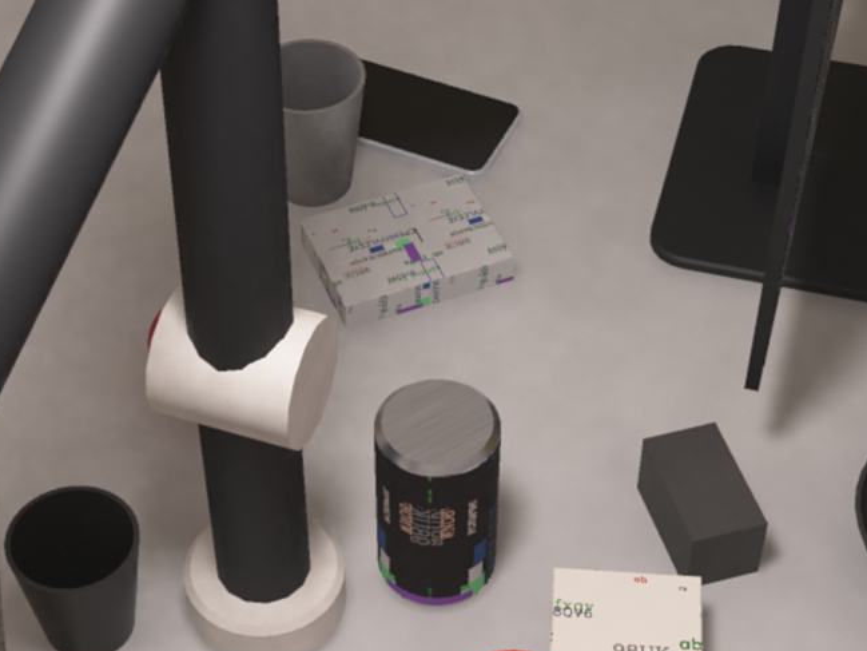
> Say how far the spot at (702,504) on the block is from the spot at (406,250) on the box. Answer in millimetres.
About 274 mm.
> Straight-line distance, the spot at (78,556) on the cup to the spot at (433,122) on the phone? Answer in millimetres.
That's roughly 429 mm.
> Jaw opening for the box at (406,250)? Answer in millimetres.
Something like 116 mm.
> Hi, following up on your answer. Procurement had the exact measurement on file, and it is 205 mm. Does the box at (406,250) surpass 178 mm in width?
yes
